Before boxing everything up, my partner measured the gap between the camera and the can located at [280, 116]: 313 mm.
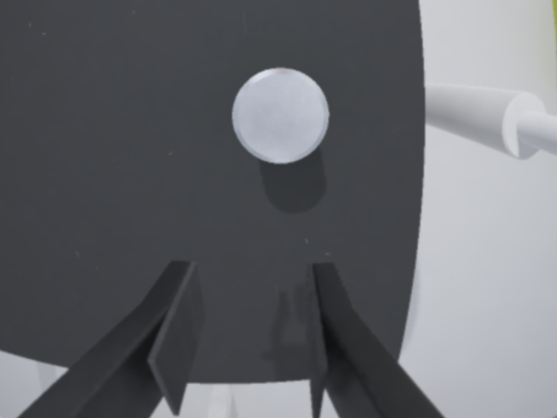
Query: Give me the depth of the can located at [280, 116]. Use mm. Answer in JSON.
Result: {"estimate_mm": 313}
